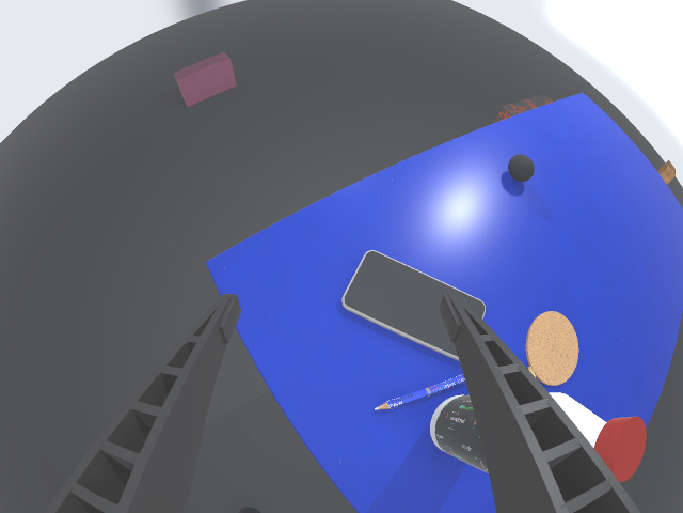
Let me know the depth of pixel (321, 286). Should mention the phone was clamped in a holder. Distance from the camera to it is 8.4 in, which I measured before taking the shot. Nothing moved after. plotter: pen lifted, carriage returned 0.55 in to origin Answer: The depth is 8.4 in.
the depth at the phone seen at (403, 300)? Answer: It's 8 in away.
